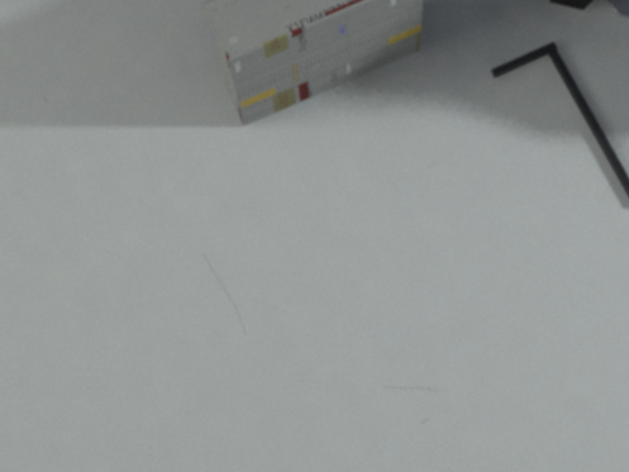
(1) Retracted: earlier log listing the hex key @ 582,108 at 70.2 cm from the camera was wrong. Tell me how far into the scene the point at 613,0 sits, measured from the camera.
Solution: 64.1 cm
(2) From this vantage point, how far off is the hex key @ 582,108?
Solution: 62.5 cm
